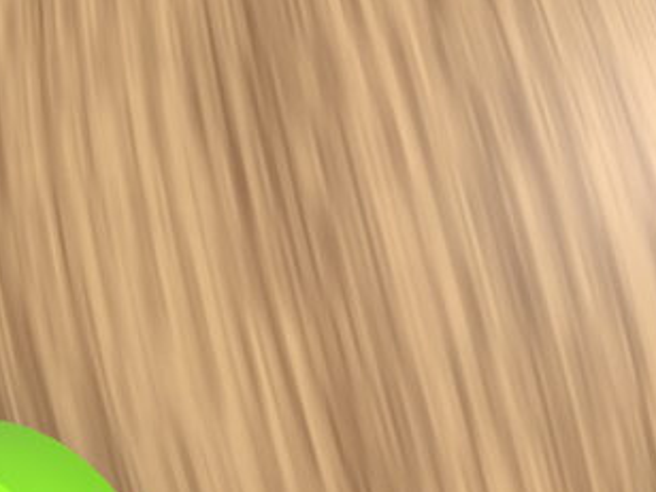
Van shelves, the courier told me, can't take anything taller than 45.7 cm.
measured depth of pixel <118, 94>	20.2 cm
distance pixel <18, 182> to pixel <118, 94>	4.1 cm
